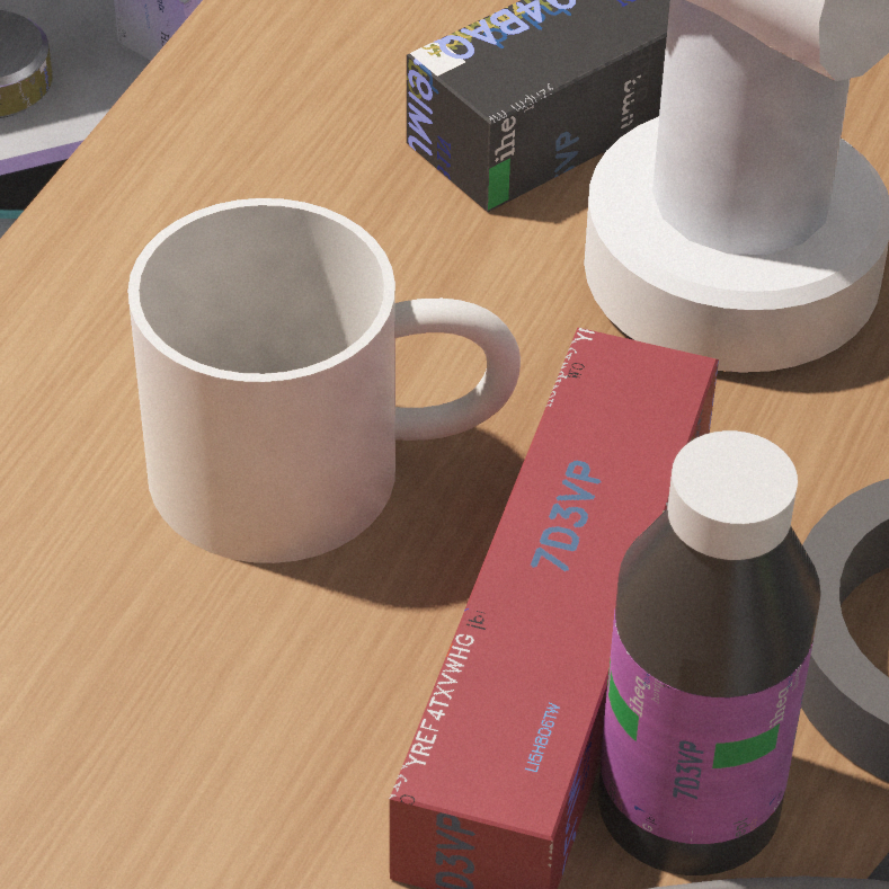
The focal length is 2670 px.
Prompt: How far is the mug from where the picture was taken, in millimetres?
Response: Around 741 millimeters.

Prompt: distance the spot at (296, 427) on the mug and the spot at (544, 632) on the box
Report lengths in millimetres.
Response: Straight line: 92 millimeters.

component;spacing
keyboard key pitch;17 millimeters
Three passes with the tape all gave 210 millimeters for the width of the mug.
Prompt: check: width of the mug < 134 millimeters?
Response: No.

